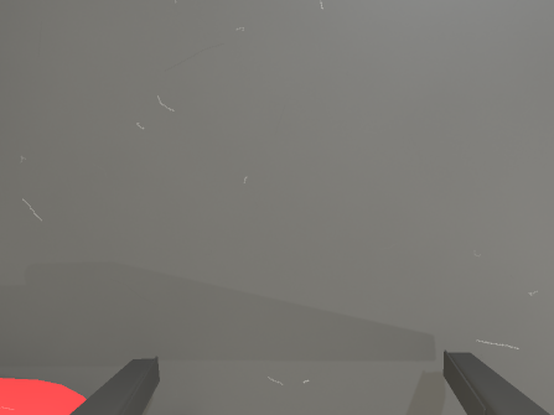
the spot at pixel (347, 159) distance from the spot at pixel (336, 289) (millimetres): 41
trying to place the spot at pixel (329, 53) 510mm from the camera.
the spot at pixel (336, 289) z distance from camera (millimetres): 143
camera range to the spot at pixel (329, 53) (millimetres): 138
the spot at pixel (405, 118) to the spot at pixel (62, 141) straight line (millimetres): 106
